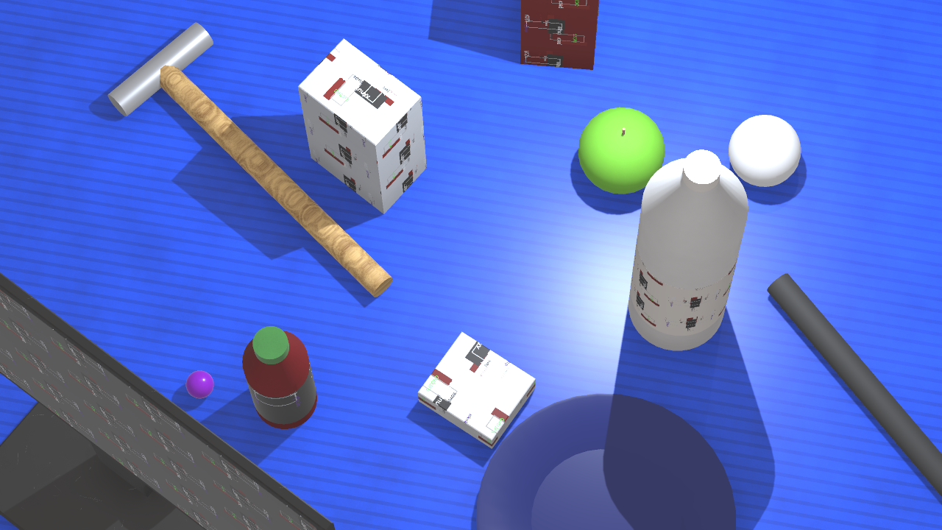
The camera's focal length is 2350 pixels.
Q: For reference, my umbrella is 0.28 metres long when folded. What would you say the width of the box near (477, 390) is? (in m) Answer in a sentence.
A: The span of the box near (477, 390) from edge to edge is 0.08 metres.
